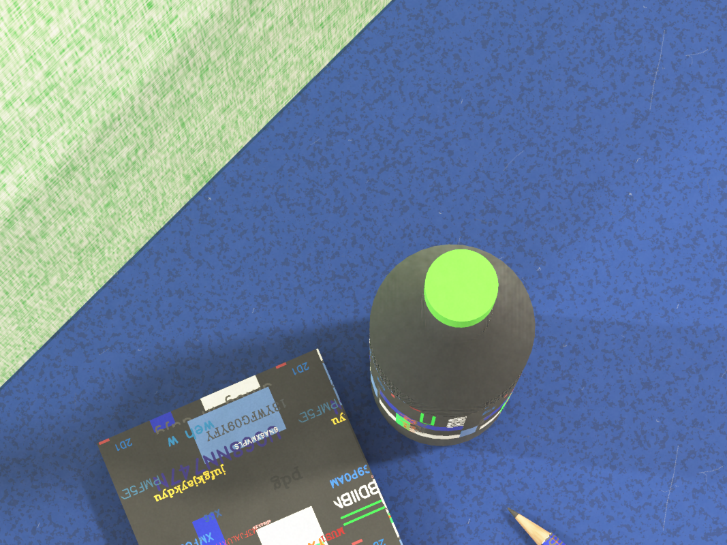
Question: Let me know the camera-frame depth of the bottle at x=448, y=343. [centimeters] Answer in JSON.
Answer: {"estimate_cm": 99.4}

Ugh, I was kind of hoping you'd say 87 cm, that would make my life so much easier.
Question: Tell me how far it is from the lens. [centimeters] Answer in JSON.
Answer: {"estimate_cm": 99.4}

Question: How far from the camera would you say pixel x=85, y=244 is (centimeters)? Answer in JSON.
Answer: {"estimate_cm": 181.8}

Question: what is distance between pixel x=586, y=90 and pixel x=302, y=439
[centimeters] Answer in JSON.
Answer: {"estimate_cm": 24.9}

